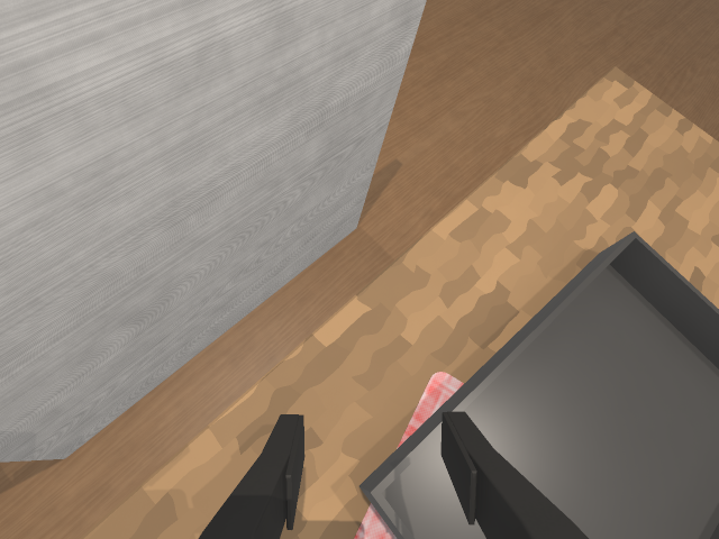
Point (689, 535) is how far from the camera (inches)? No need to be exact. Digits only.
11
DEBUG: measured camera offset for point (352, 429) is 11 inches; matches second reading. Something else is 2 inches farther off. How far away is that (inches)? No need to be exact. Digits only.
13
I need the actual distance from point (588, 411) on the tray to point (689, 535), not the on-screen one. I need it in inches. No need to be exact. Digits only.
4
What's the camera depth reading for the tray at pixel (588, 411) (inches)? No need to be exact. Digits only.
12
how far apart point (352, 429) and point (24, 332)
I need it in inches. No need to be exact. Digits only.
20
